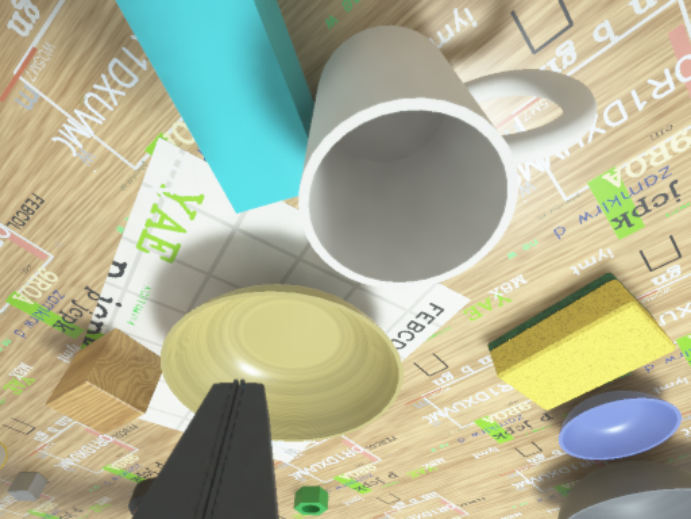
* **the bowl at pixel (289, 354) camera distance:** 31.8 cm.
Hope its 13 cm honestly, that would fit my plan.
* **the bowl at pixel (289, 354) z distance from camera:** 31.8 cm.
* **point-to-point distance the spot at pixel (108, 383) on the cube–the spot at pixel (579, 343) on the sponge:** 30.7 cm.
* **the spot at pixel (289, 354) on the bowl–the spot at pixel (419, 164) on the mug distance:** 17.9 cm.
